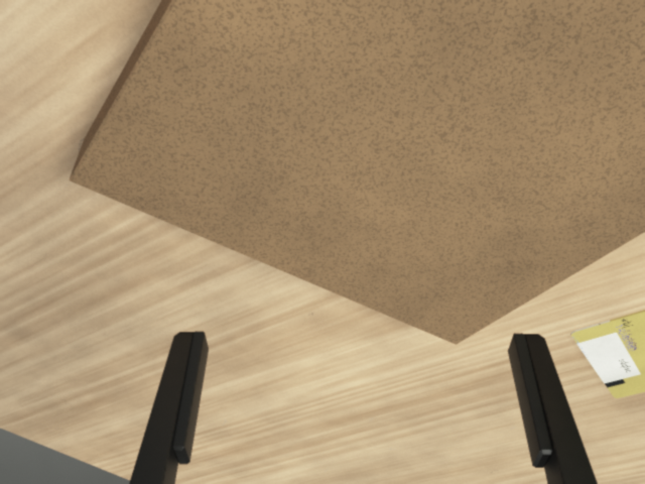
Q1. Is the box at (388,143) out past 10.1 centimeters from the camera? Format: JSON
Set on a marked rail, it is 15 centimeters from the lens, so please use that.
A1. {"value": true}

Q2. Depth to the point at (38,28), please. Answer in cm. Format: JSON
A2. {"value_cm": 14.7}

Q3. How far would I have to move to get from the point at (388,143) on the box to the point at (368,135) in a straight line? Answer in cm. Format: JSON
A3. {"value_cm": 0.5}

